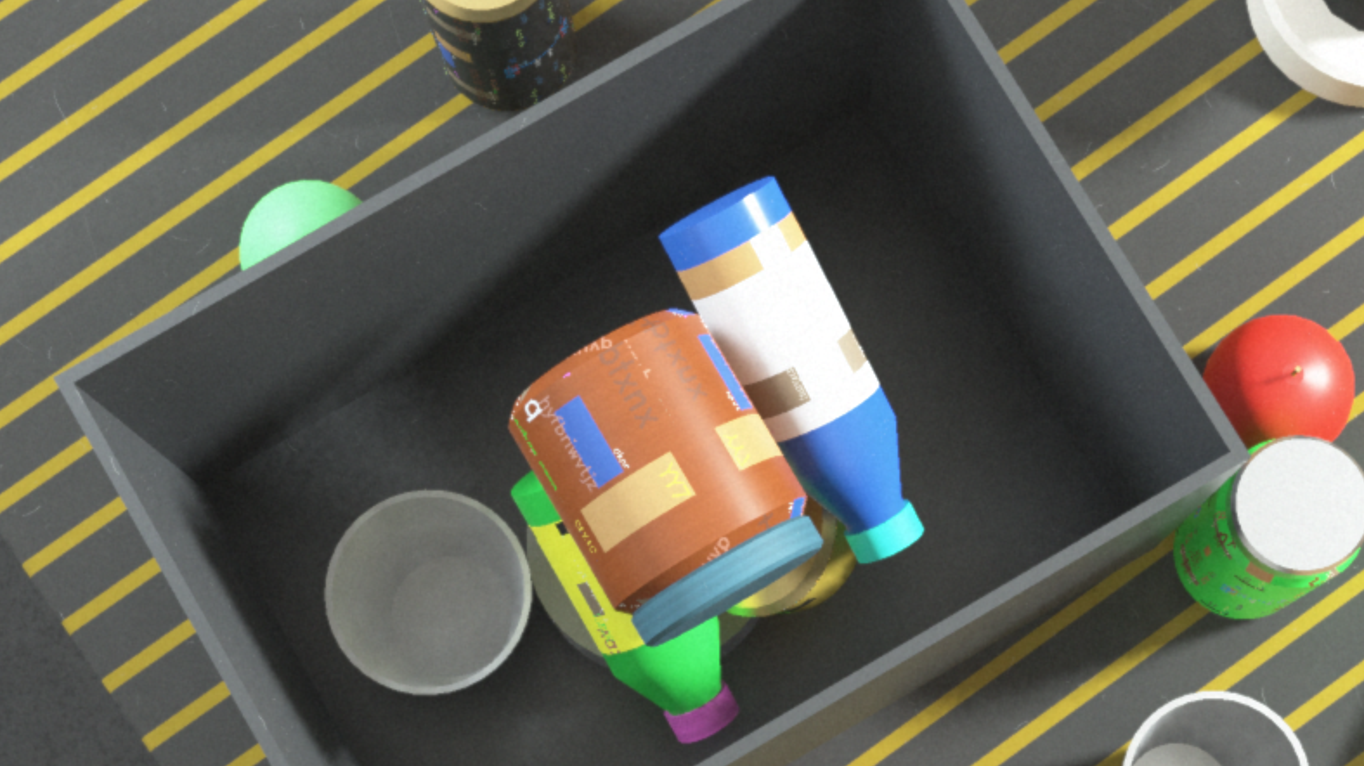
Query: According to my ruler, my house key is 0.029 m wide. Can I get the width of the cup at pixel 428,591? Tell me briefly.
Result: The cup at pixel 428,591 measures 0.09 m across.
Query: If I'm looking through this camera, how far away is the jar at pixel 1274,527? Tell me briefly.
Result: Along the camera's viewing axis, the jar at pixel 1274,527 is 0.997 m out.
